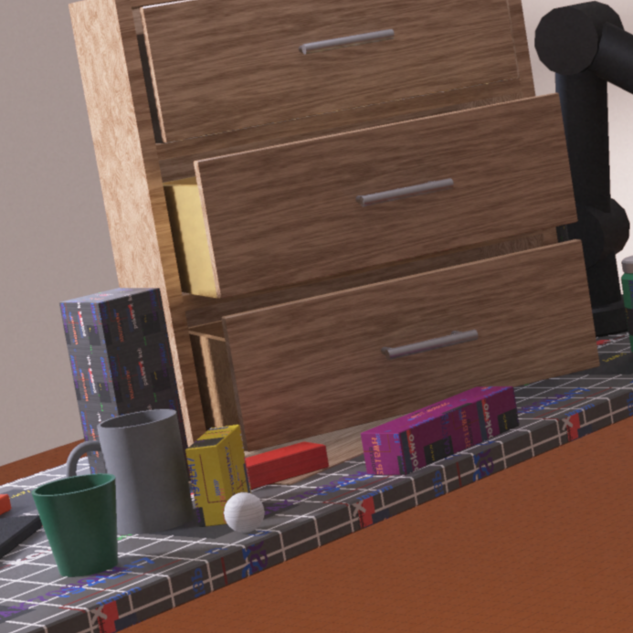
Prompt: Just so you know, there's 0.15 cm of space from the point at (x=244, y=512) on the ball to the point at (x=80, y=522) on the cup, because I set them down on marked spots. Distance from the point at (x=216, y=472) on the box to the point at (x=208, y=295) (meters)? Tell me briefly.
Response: My estimate is 0.29 meters.

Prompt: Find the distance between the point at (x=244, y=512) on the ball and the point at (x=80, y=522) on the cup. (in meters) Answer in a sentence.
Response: About 0.15 meters, going by the photo. Is 0.15 cm a typo?

